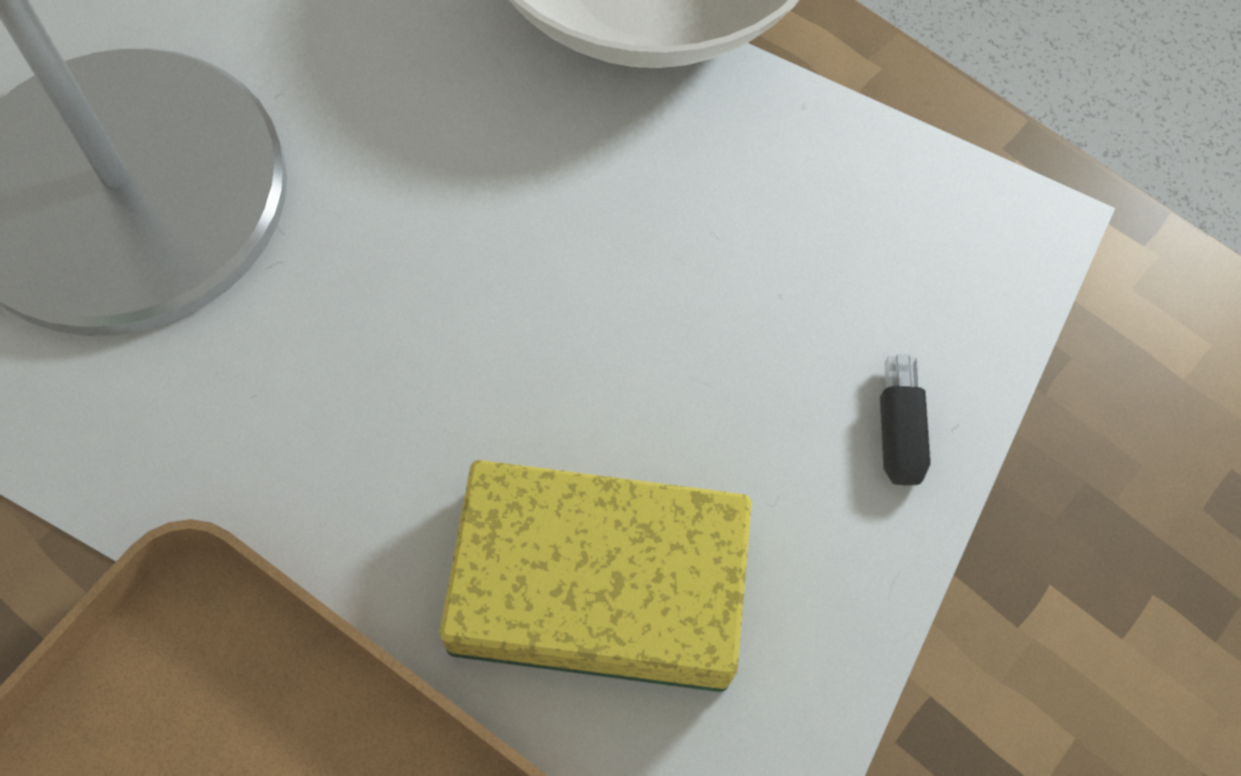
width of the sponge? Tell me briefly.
Maybe 7.1cm.
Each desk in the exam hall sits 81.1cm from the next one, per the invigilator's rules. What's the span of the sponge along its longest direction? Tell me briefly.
10.3cm.
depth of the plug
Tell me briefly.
Close to 48.6cm.
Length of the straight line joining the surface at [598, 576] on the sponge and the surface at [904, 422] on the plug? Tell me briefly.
Looks like 13.7cm.
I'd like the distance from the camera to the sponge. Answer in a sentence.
The camera is 44.2cm from the sponge.
